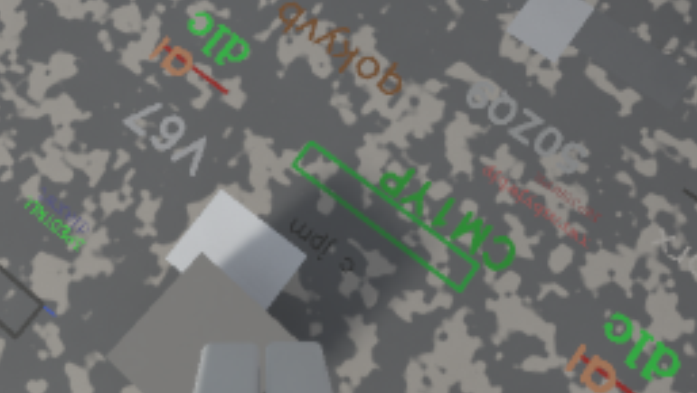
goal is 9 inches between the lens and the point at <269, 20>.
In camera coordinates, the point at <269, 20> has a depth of 13 inches.
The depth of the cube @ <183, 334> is 10 inches.
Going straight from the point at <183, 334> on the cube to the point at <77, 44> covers 5 inches.
